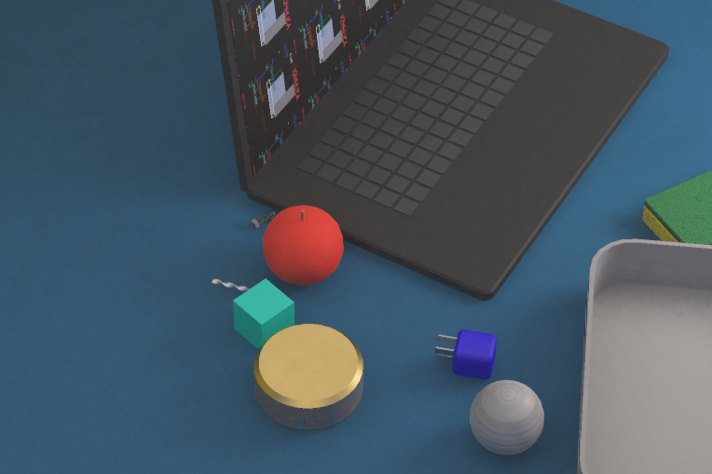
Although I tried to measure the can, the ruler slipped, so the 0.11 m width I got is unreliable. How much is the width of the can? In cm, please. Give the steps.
Distance from the camera ≈ 184.9 cm
Endpoints: (254, 376), (362, 376)
Apparent size = 362 - 254 = 108 px
Focal length ≈ 2400 px
True size = distance from the camera · apparent size / focal length = 184.9 · 108 / 2400 = 8.3 cm
